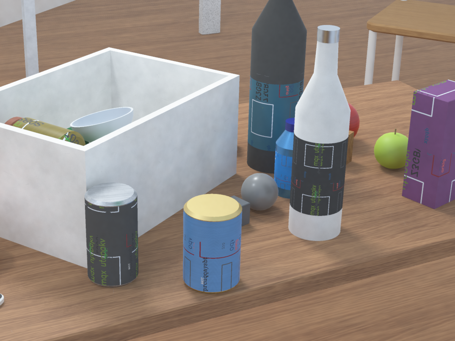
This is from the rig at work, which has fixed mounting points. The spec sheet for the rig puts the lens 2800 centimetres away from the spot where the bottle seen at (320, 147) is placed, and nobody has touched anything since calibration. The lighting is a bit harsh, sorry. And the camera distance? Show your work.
2800 centimetres can't be right, so I'll go by the picture.
Real size ≈ 30.6 cm
Edges: (312, 240), (330, 25)
Size in the image = √((330 - 312)² + (240 - 25)²) = 216 px
Focal length ≈ 920 px
Depth = focal length · real size / size in the image = 920 · 30.6 / 216 = 130.3 cm
